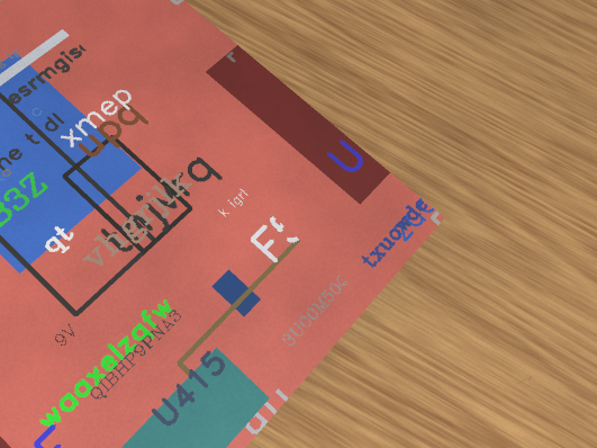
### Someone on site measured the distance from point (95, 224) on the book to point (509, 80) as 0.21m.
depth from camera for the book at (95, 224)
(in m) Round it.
0.23

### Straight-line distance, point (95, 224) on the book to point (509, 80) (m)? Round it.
0.21

